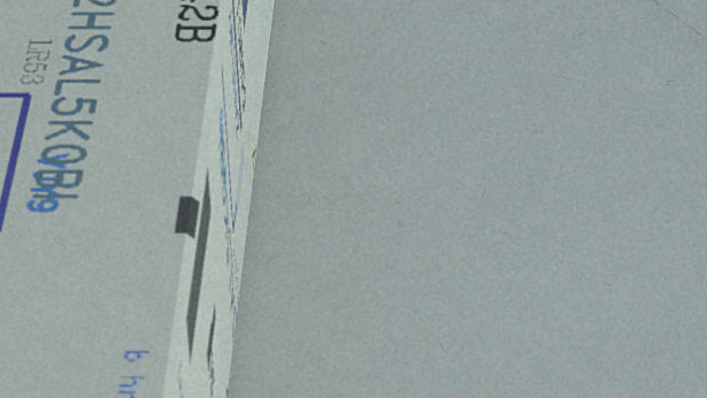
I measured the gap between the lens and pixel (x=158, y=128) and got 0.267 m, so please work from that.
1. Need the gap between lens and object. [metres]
0.267m
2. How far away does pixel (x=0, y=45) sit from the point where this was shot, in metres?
0.278m
